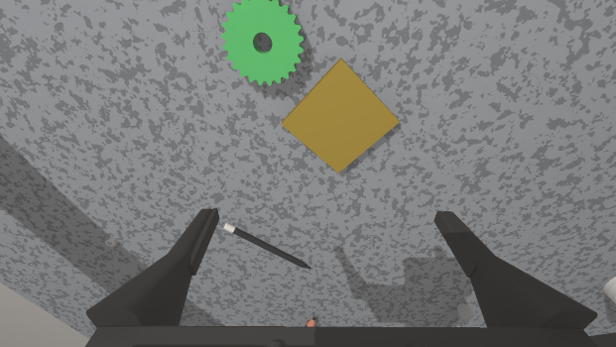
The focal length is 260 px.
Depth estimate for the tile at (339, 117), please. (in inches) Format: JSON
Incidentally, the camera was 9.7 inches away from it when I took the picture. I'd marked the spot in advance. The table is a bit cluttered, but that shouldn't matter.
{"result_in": 9.7}
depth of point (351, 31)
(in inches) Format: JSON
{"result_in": 8.6}
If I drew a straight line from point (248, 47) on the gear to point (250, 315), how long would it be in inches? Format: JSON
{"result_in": 16.6}
